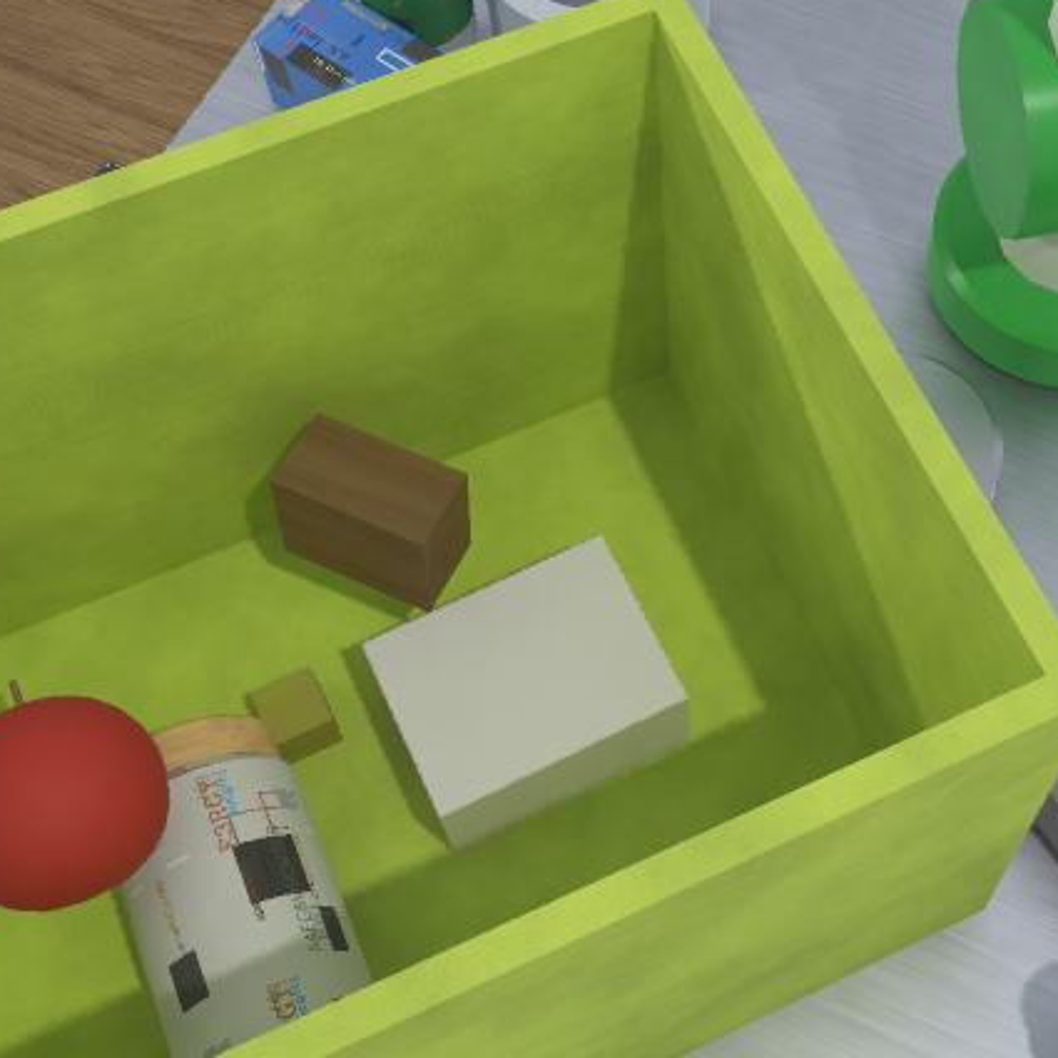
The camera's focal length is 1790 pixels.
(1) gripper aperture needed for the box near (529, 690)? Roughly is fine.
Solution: roughly 9 cm
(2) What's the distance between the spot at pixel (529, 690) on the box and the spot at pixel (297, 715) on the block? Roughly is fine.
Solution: roughly 9 cm
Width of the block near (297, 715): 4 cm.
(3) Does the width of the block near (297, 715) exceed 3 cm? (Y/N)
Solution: Y
